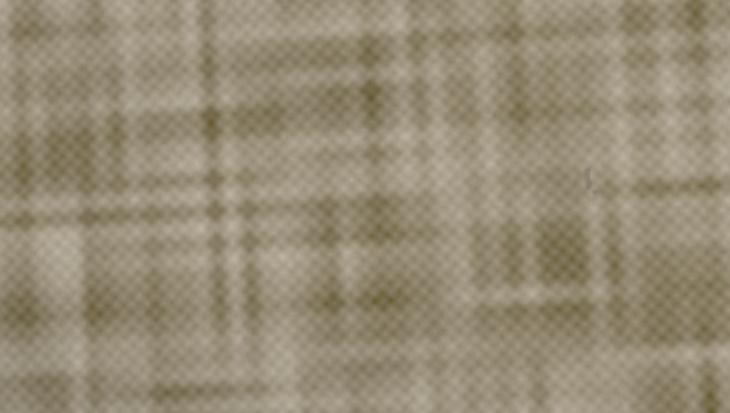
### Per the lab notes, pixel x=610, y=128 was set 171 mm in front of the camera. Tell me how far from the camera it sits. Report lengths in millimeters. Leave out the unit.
171

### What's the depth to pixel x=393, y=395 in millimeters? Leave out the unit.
169

